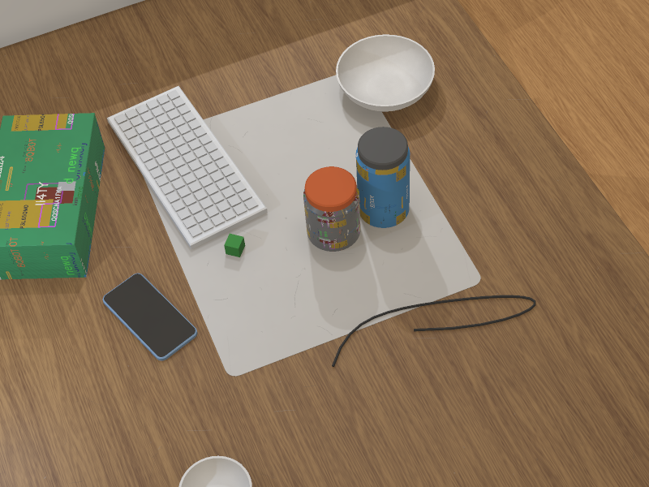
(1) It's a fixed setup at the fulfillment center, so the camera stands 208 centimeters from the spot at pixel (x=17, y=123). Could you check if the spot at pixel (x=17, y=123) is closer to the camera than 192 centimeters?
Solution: No.
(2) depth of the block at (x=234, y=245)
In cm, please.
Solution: 199 centimeters.
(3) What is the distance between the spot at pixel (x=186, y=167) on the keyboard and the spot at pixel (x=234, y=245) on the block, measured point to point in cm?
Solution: 20 centimeters.
